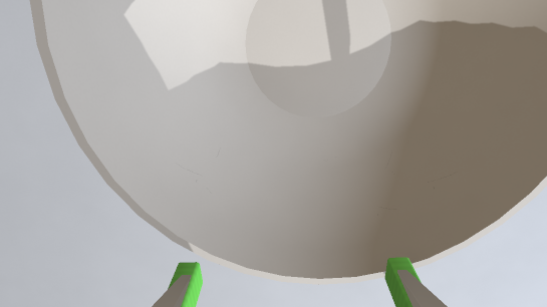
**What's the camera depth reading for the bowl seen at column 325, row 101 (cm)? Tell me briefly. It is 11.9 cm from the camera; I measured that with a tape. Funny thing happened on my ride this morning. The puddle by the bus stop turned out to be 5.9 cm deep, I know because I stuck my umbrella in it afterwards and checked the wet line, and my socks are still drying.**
That's given as 11.9 cm.

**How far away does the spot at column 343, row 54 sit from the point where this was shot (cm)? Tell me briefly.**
That's 11.2 cm.

